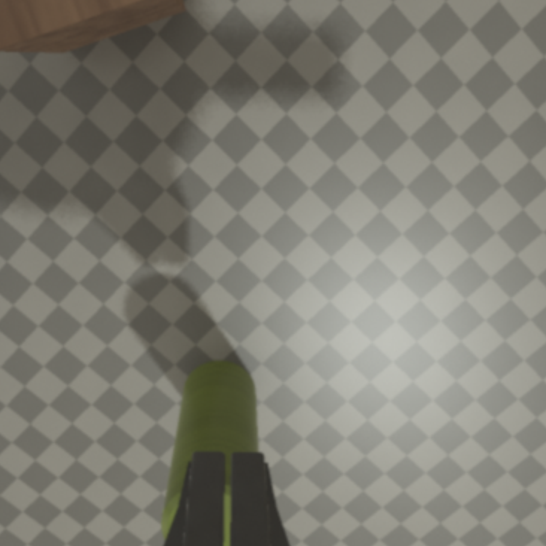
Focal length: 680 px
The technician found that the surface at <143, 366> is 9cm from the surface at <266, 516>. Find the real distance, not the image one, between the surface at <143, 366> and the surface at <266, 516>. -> 9cm
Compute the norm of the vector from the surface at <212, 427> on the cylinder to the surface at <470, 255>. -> 8cm
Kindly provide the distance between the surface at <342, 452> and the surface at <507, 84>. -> 10cm
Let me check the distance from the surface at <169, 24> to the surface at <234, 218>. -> 5cm
